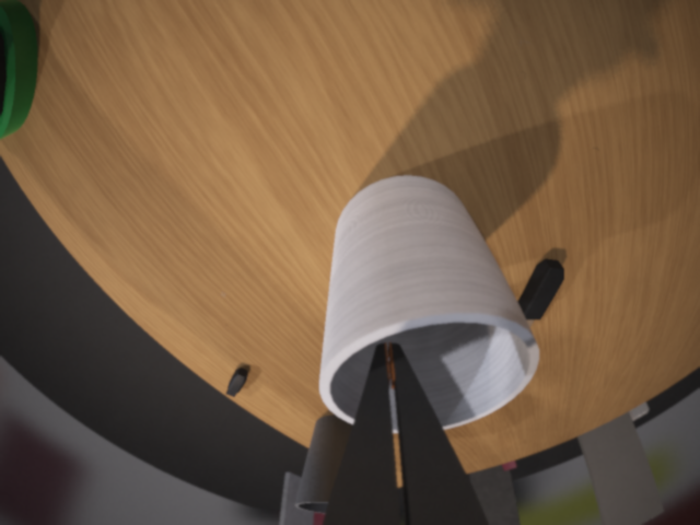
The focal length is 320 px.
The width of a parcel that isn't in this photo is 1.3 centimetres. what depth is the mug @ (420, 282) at Around 7.7 centimetres.
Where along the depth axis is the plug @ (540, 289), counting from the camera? 15.4 centimetres or so.
